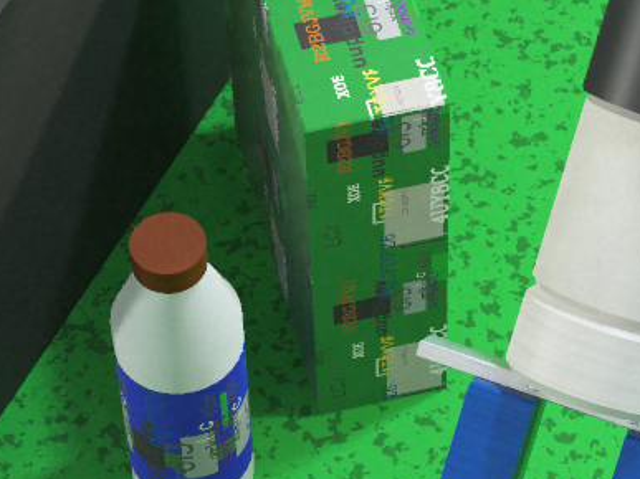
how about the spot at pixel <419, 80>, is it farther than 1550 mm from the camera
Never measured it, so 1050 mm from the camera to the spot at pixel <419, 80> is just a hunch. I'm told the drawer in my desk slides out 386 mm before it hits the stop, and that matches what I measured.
Nope.
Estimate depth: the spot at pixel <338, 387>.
The depth of the spot at pixel <338, 387> is 1243 mm.
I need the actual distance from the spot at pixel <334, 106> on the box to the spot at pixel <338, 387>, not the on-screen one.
A straight line from the spot at pixel <334, 106> on the box to the spot at pixel <338, 387> would be 180 mm long.
